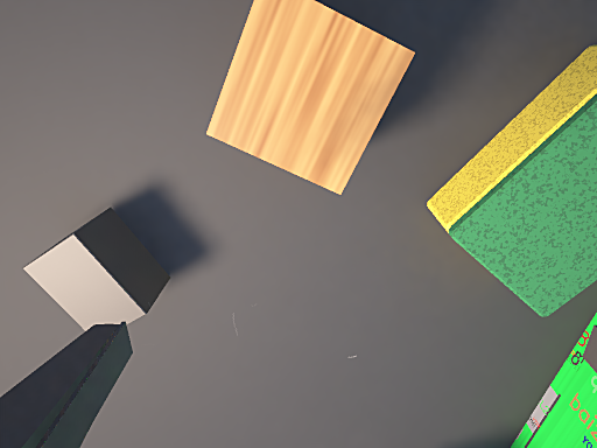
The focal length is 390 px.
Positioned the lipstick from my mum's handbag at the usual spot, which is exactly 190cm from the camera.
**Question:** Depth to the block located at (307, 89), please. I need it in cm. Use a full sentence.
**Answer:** The camera is separated from the block located at (307, 89) by 12.3cm.

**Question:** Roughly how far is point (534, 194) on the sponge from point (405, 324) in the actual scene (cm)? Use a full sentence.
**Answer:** Point (534, 194) on the sponge and point (405, 324) are 10.1cm apart.

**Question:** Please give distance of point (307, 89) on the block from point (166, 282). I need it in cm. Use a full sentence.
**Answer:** In the real scene, point (307, 89) on the block and point (166, 282) are separated by 12.9cm, point to point.

